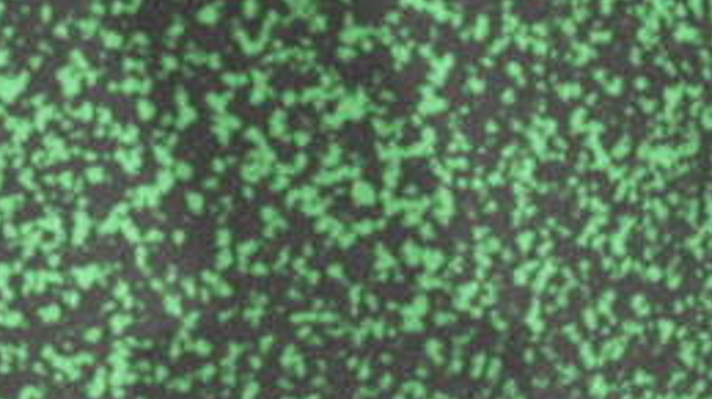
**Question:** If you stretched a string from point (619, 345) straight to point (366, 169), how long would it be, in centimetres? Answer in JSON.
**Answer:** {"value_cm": 13}

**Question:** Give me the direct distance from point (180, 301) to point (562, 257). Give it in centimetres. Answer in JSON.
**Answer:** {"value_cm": 14.5}

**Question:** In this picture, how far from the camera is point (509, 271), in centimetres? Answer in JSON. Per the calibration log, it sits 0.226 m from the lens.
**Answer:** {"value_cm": 22.6}

